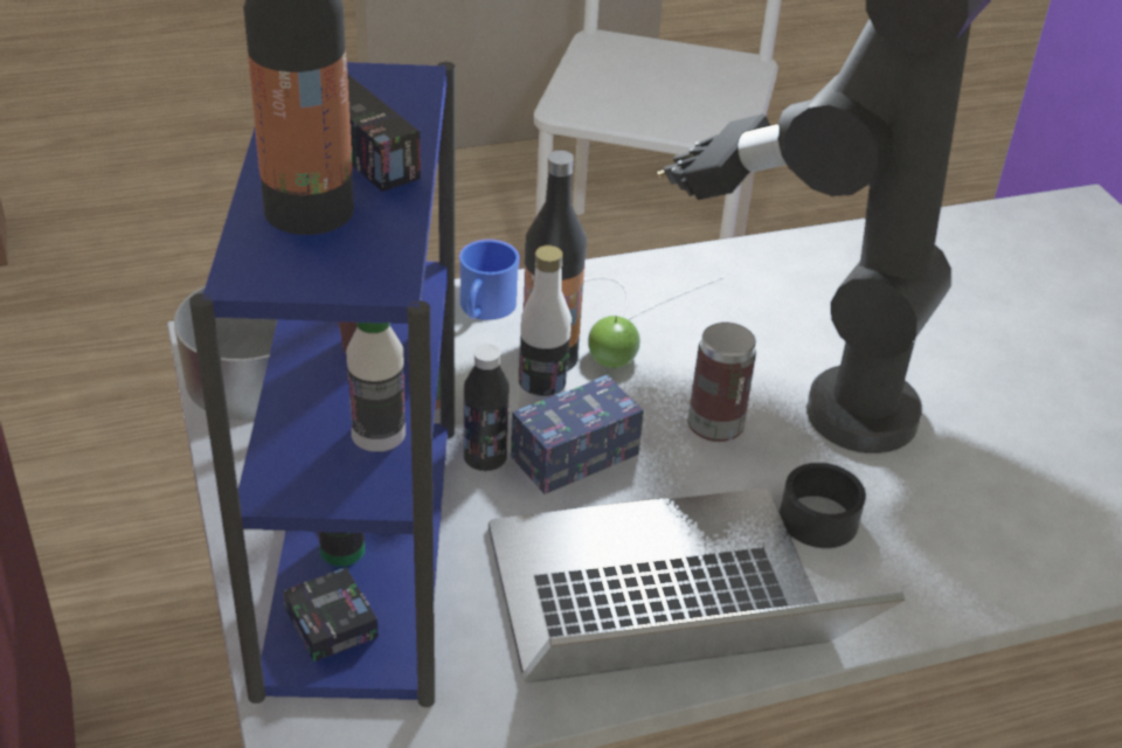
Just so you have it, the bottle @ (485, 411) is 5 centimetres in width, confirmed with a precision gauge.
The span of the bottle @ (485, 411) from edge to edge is 5 centimetres.
